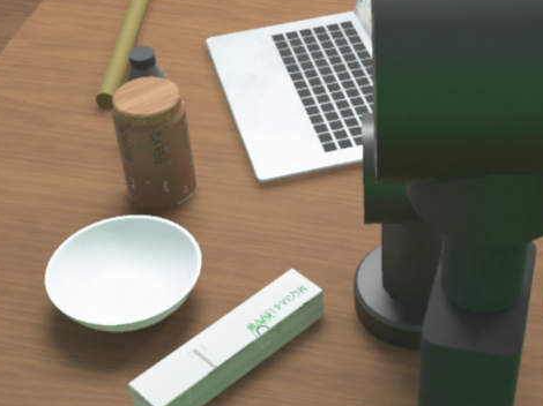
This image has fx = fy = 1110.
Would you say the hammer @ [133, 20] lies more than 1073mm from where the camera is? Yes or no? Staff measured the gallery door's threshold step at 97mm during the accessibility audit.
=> Yes
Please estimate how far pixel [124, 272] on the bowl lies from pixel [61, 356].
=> 120mm
